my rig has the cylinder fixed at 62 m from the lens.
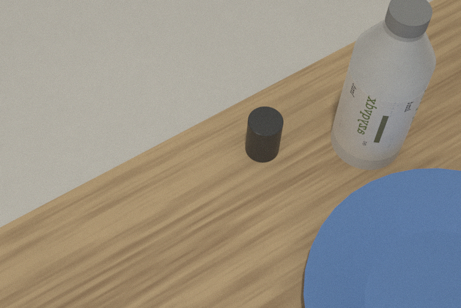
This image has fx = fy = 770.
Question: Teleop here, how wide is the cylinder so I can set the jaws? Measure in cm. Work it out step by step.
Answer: 62 m can't be right, so I'll go by the picture.
Distance from the camera ≈ 62.4 cm
Opposite edges: (246, 132), (281, 136)
Span in the image = √((281 - 246)² + (136 - 132)²) = 35 px
Physical span = distance from the camera · span in the image / focal length = 62.4 · 35 / 770 = 2.8 cm
